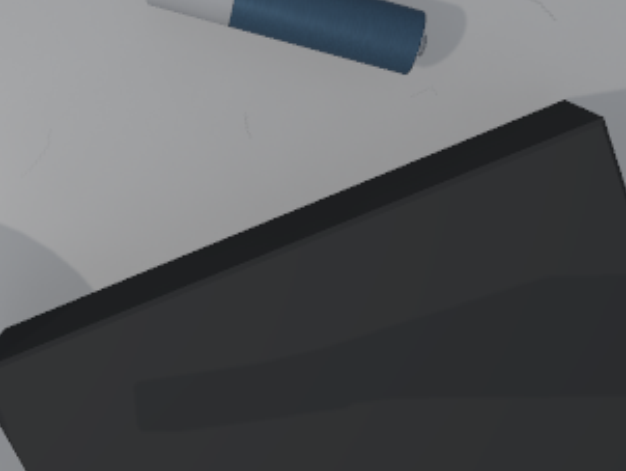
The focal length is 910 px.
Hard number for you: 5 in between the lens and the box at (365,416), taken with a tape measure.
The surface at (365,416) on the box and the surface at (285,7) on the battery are 2 in apart.
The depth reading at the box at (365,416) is 5 in.
